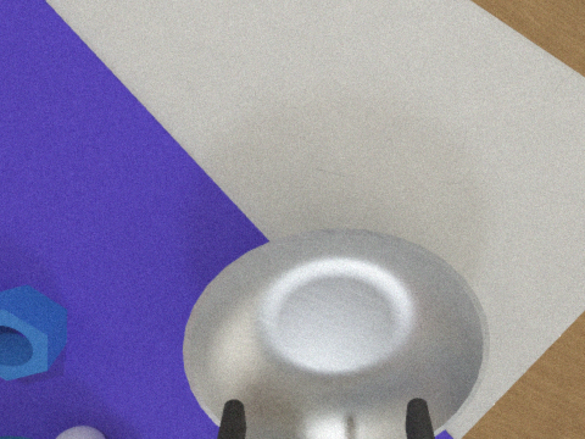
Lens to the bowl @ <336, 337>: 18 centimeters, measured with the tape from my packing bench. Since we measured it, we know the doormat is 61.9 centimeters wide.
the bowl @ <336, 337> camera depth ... 18 centimeters
